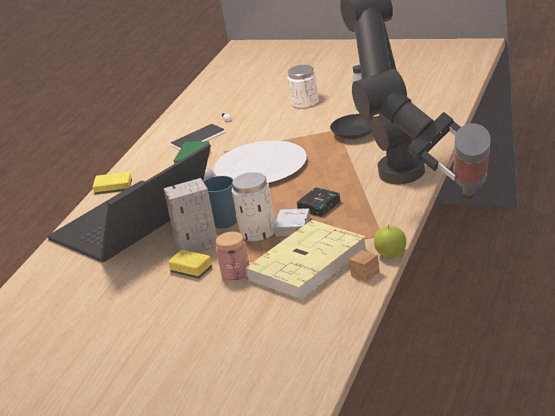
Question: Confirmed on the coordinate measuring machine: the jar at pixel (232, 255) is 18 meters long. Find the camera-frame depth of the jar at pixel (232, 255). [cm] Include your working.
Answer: 18 meters can't be right, so I'll go by the picture.
Actual span ≈ 10.9 cm
Edges: (227, 232), (237, 279)
Span in the image = sqrt((237 - 227)^2 + (279 - 232)^2) = 48 px
Focal length ≈ 1180 px
Depth = focal length * actual span / span in the image = 1180 * 10.9 / 48 = 268.0 cm
